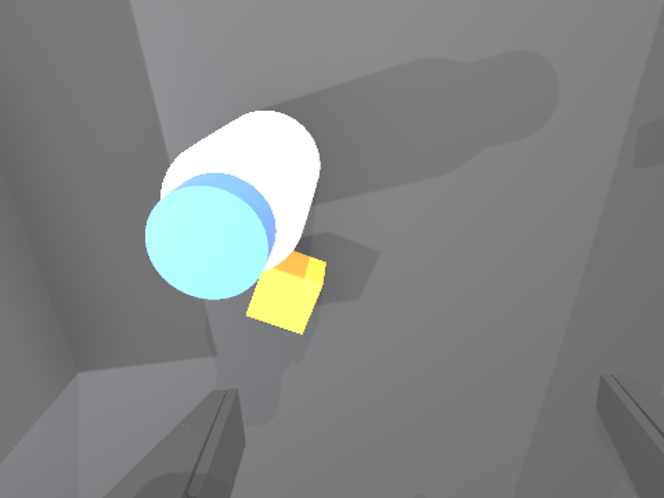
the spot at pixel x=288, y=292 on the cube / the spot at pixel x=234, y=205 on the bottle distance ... 9 centimeters
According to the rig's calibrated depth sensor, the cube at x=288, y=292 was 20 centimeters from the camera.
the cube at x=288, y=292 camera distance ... 20 centimeters
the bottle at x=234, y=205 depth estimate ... 12 centimeters
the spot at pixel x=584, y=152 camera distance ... 20 centimeters
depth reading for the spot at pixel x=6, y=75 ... 20 centimeters
